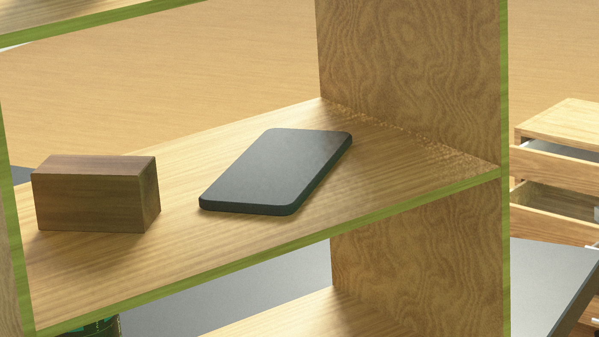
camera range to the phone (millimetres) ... 1008
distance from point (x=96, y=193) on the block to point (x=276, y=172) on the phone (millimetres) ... 143
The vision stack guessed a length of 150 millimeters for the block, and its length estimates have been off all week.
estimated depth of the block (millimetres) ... 936
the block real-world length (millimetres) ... 87
